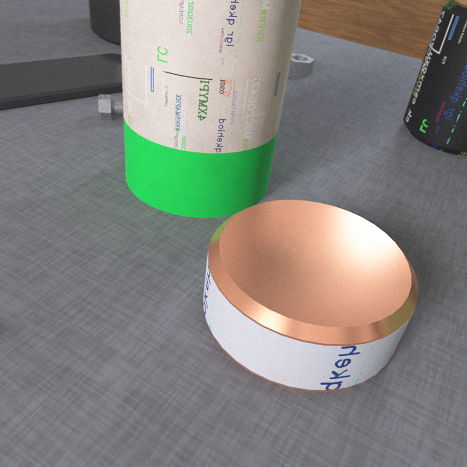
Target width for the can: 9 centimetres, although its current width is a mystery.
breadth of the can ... 8 centimetres
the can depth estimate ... 17 centimetres
